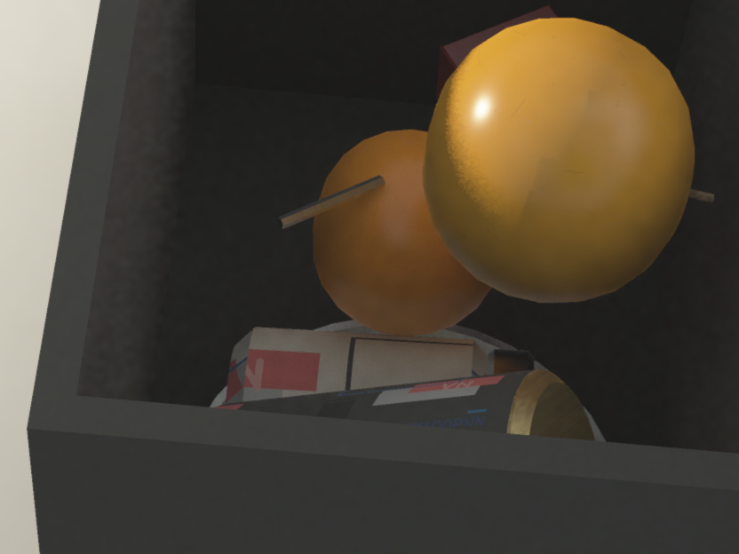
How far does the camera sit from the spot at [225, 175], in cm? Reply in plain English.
Depth: 91 centimeters.

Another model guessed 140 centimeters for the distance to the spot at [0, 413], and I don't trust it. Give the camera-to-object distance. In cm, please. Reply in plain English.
Roughly 85 centimeters from the viewpoint.

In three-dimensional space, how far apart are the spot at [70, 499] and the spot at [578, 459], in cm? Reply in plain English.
About 13 centimeters, straight-line.

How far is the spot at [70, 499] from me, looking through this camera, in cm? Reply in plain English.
Somewhere near 61 centimeters.

